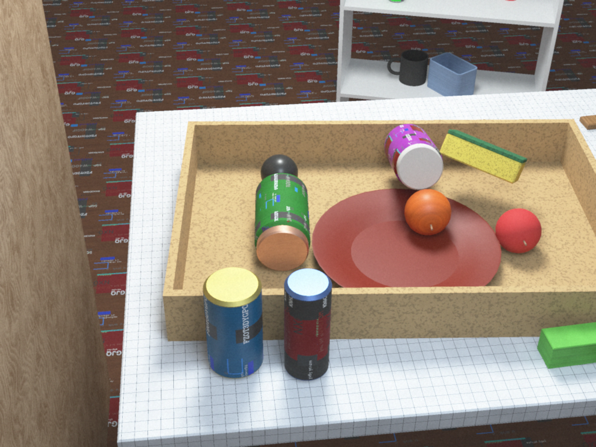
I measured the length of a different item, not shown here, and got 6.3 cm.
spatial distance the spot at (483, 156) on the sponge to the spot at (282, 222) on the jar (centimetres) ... 30.4
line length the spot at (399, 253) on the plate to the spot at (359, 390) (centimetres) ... 25.2
